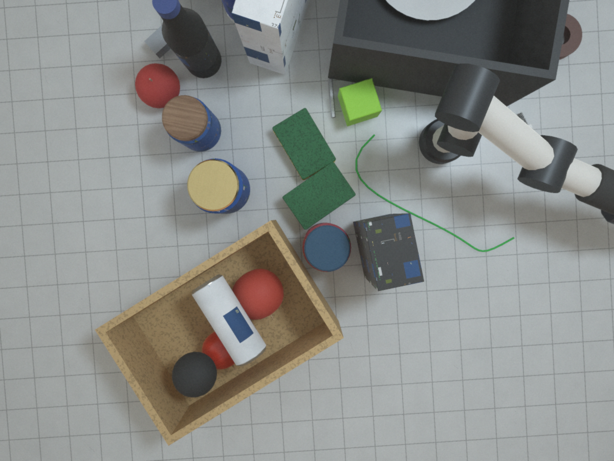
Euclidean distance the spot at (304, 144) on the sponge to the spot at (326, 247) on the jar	182 mm
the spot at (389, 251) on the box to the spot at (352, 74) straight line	298 mm
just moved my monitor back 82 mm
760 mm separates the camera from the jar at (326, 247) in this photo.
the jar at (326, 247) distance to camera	760 mm
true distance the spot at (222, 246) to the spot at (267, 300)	141 mm
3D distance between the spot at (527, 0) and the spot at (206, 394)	834 mm
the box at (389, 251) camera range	699 mm
